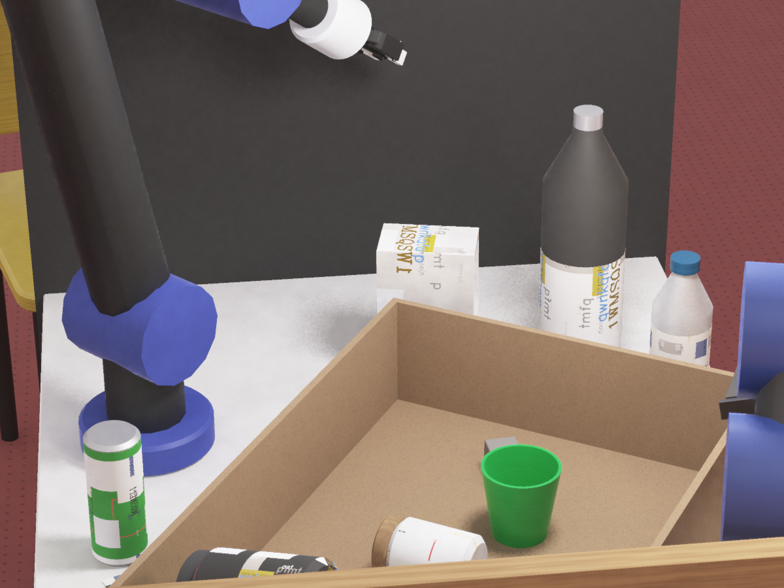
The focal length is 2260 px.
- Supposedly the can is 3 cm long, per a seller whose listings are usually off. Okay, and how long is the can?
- ~14 cm
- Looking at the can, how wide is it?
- ~5 cm
